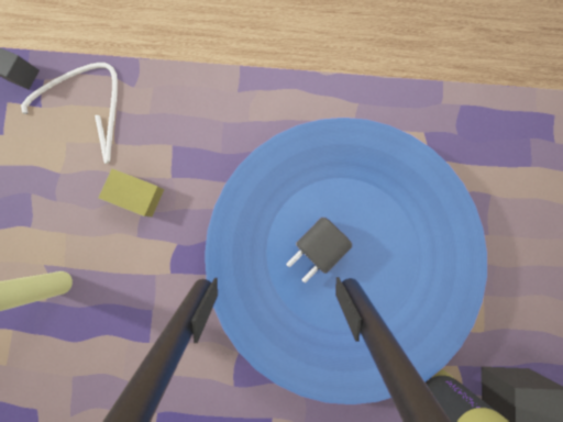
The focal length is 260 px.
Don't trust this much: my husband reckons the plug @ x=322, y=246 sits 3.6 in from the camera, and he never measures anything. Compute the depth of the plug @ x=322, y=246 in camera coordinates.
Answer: 8.7 in
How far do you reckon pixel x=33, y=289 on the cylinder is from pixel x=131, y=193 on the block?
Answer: 3.9 in
